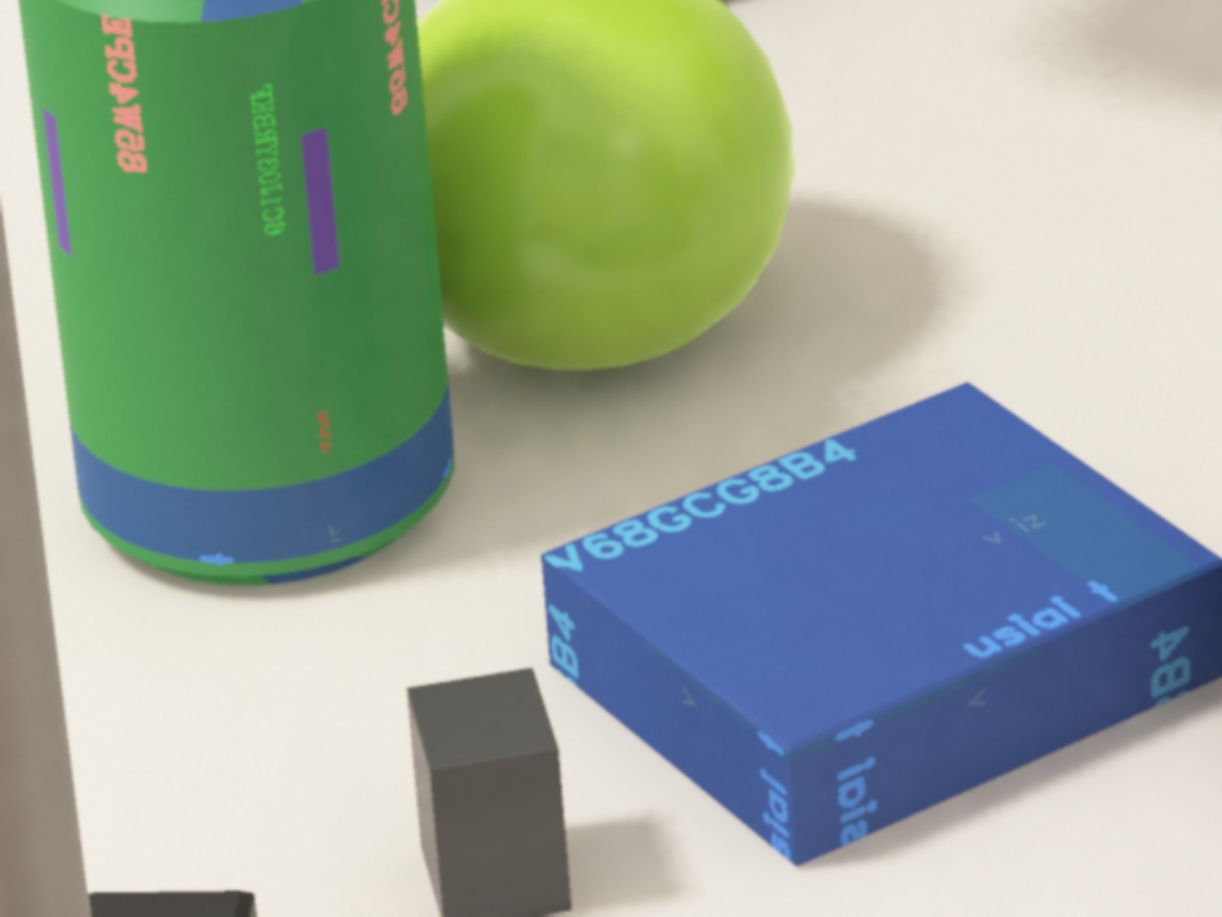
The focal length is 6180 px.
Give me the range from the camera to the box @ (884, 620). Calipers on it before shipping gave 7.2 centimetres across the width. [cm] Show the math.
Physical span = 7.2 cm (your figure)
Endpoints: (626, 727), (1155, 513)
Span in the image = √((1155 - 626)² + (727 - 513)²) = 571 px
Depth = focal length × physical span / span in the image = 6180 × 7.2 / 571 = 77.9 cm
